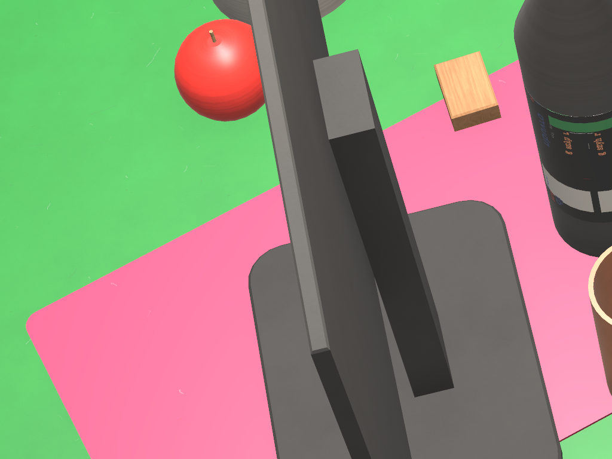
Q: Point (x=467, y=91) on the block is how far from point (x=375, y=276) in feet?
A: From point (x=467, y=91) on the block to point (x=375, y=276) it is 0.9 ft.
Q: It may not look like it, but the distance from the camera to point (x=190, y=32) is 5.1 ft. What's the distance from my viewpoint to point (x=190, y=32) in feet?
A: The distance from the camera to point (x=190, y=32) is 5.1 ft.
